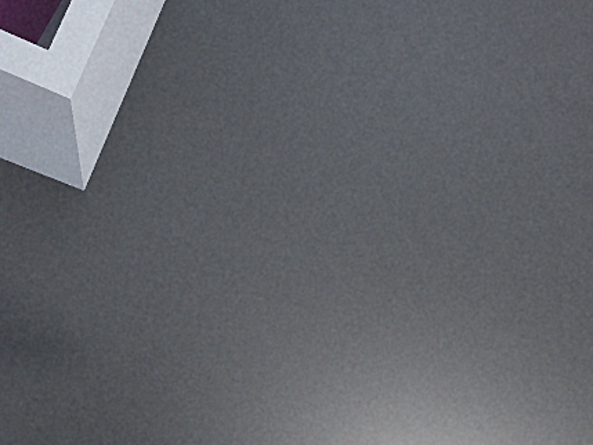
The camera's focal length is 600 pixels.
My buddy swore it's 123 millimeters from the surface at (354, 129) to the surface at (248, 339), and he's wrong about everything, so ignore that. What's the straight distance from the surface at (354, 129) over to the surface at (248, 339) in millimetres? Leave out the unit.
91
